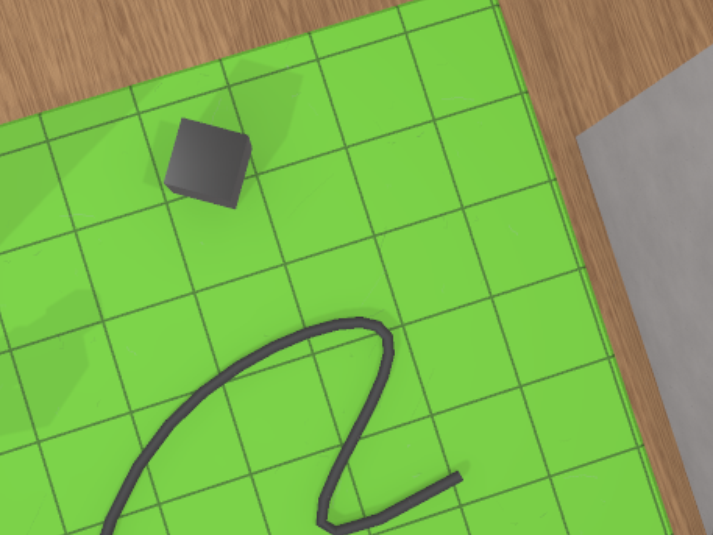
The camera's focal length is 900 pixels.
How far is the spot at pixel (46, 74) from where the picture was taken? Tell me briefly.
It's roughly 1.293m from the lens.

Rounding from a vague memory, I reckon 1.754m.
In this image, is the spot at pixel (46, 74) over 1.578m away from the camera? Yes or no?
no

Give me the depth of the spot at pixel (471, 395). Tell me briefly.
Maybe 0.411m.

